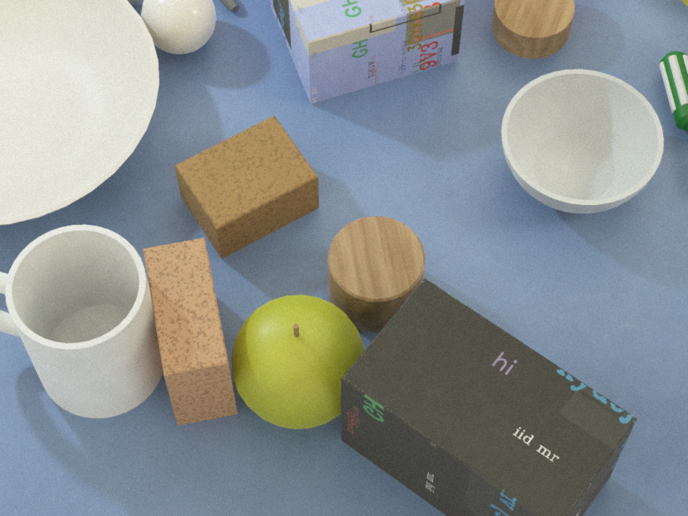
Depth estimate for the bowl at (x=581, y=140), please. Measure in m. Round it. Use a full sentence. The depth of the bowl at (x=581, y=140) is 0.81 m.
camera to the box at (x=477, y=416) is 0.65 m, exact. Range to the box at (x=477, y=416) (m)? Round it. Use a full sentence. The distance from the camera to the box at (x=477, y=416) is 0.65 m.
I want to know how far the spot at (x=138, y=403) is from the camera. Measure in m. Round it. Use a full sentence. The camera is separated from the spot at (x=138, y=403) by 0.74 m.
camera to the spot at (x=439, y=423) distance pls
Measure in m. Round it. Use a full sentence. The depth of the spot at (x=439, y=423) is 0.65 m.
